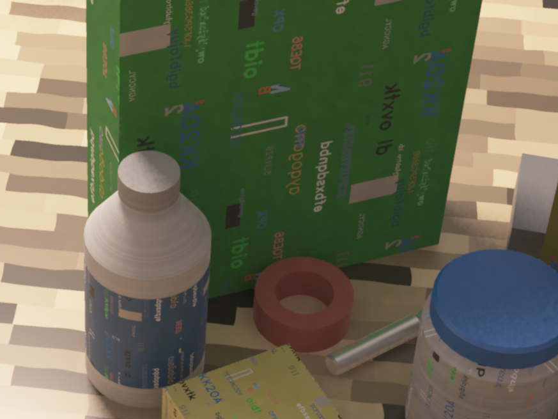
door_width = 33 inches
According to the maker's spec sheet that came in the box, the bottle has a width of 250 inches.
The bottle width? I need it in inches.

I think there's been a mix-up: it looks like 2.4 inches, not 250 inches.

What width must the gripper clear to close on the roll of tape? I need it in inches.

~2.1 inches

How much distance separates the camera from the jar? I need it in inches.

~35 inches

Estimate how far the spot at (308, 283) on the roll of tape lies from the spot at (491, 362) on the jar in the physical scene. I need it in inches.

~6.5 inches

